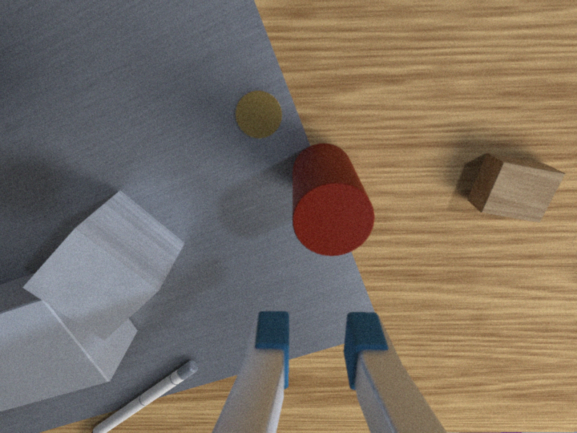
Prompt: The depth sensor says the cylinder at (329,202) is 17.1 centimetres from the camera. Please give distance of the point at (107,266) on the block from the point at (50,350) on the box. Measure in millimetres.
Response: It comes to 89 mm.

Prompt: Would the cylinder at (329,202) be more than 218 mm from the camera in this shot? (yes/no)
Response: No.

